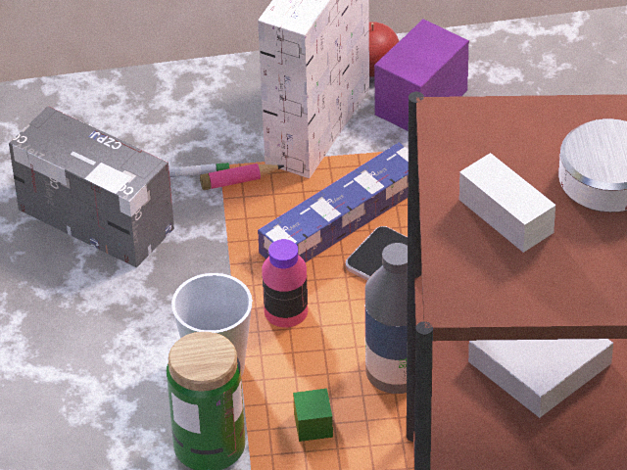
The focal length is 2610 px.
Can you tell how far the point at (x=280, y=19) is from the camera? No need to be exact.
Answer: 9 ft
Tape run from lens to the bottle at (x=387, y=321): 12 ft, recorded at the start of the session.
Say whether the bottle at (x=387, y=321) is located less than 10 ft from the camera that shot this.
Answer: no
